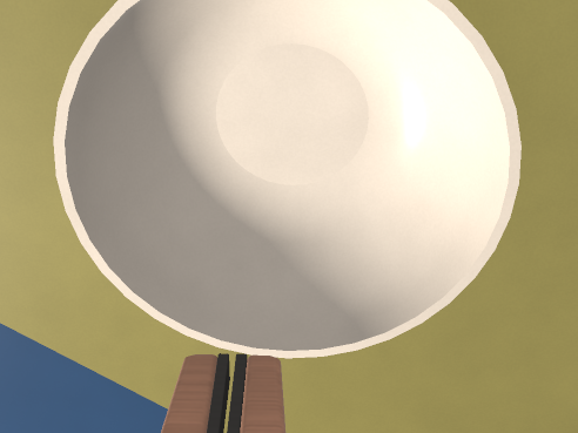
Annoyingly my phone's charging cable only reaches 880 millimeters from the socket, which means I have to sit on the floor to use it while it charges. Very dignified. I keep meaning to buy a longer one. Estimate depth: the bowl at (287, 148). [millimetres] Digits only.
253
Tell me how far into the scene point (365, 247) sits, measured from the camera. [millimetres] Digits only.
256
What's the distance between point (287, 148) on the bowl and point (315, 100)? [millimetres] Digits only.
19
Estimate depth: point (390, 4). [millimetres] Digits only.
213
